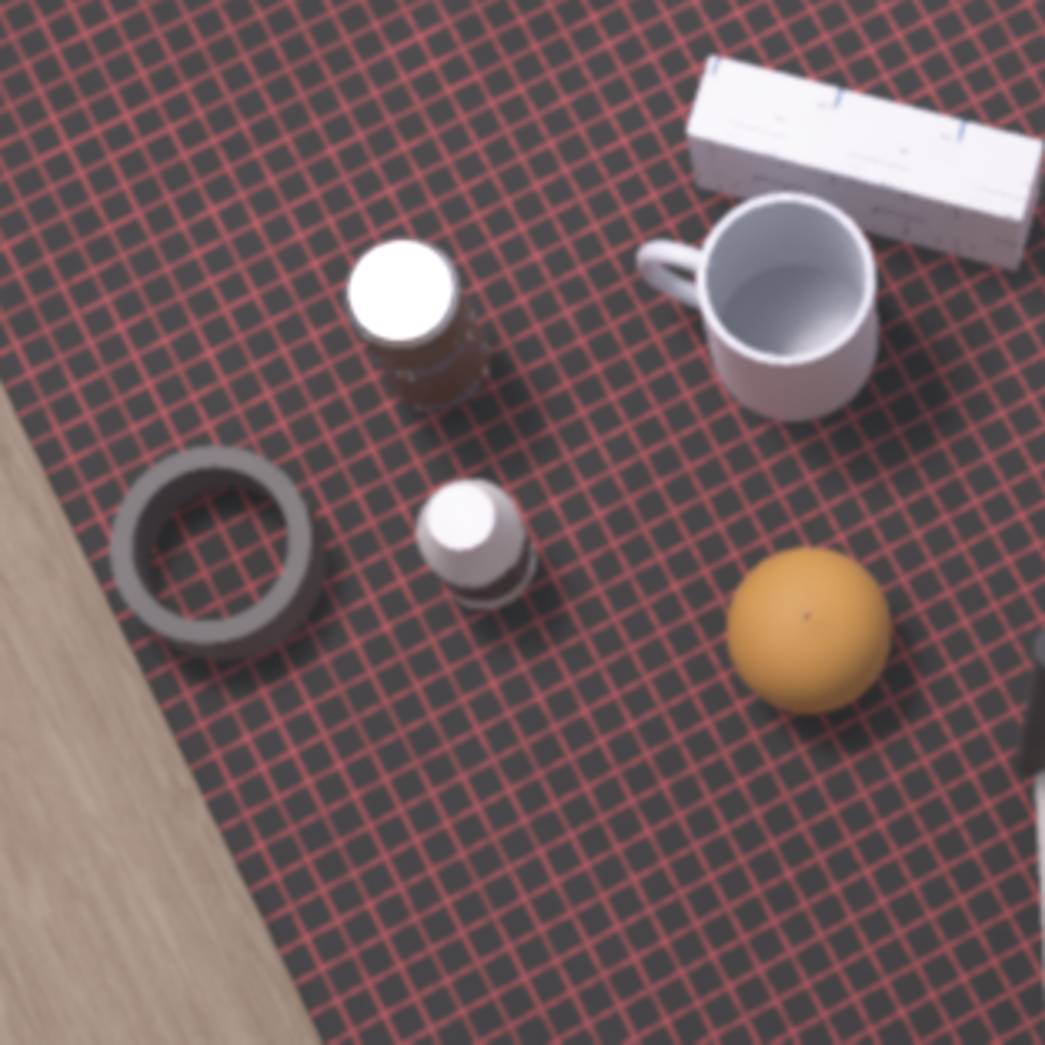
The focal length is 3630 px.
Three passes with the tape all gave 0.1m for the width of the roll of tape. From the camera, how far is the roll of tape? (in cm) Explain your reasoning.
True size = 10.0 cm (as stated)
Edges: (144, 476), (295, 627)
Apparent size = √((295 − 144)² + (627 − 476)²) = 214 px
Distance = focal length × true size / apparent size = 3630 × 10.0 / 214 = 169.6 cm
